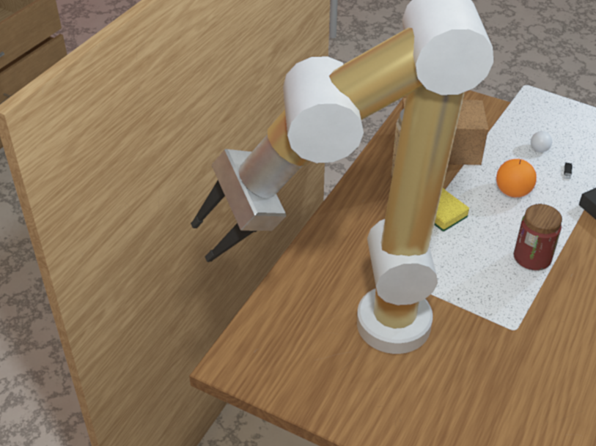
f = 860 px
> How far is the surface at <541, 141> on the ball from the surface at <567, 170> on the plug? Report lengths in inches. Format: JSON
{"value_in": 3}
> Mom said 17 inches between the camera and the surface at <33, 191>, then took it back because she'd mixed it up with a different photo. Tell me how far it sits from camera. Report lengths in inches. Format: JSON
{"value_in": 48}
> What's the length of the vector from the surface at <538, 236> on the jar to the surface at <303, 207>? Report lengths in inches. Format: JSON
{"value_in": 35}
